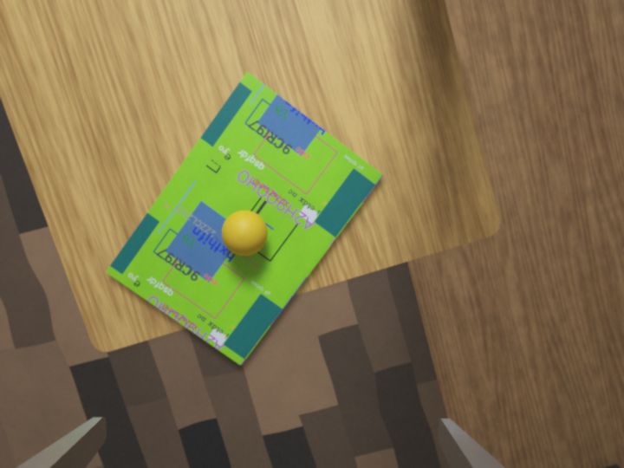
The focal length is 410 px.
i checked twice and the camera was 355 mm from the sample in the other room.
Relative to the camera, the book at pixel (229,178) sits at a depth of 401 mm.
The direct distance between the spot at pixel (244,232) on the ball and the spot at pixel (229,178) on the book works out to 69 mm.
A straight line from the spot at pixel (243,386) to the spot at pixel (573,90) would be 1417 mm long.
